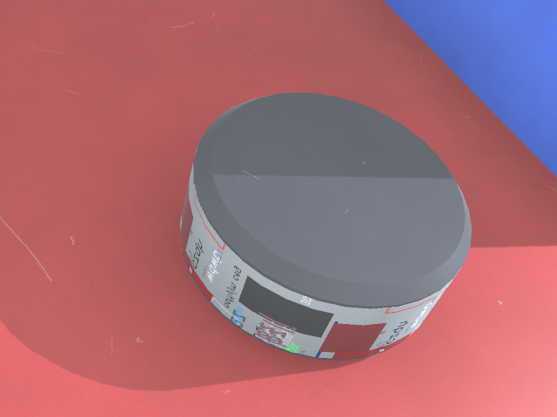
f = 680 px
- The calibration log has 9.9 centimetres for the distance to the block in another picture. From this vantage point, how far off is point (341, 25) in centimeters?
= 32.6
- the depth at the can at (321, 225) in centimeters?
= 18.2
